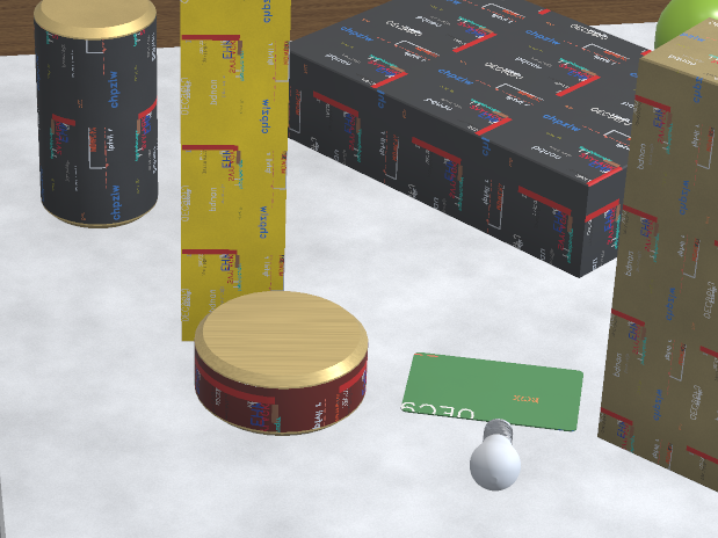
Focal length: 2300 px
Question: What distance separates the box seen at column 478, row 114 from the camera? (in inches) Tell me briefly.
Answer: Depth: 50.5 inches.

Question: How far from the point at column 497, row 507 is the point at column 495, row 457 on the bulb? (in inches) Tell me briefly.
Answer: My estimate is 0.9 inches.

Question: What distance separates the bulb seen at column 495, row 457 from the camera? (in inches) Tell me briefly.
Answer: 41.9 inches from the camera.

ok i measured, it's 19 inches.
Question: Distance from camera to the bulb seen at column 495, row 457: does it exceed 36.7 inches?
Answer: no

